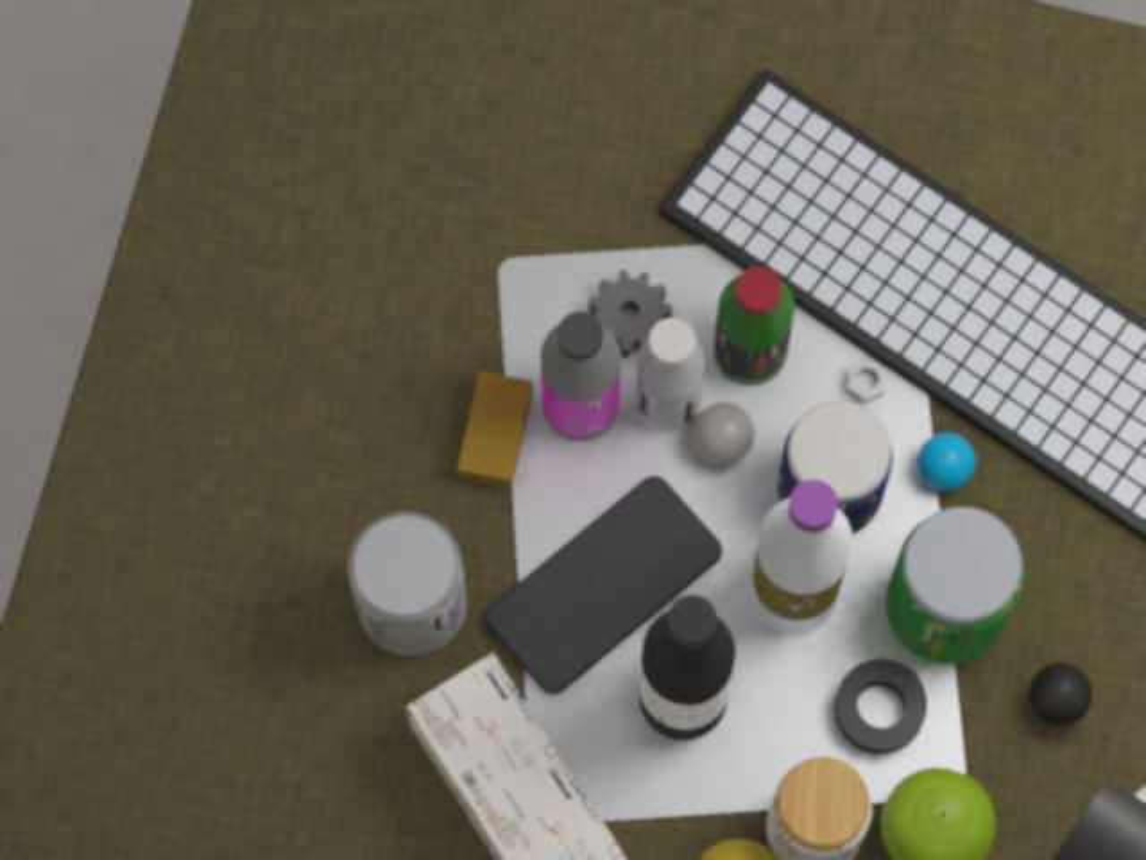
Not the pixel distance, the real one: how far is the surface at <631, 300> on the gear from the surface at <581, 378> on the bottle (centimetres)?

About 14 centimeters apart.

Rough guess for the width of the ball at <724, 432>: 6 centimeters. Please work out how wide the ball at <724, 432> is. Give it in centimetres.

Roughly 4 centimeters.

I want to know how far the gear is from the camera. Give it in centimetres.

I'd say 250 centimeters.

